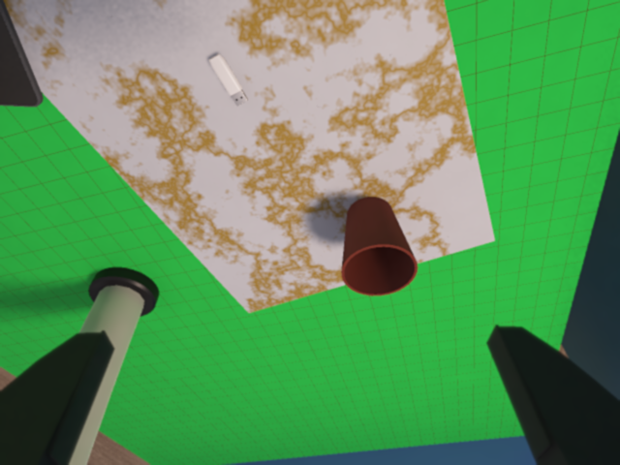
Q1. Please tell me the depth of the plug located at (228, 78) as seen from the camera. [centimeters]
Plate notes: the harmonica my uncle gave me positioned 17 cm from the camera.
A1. 35.8

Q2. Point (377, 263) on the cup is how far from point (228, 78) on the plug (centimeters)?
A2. 25

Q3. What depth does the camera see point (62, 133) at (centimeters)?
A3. 40.4

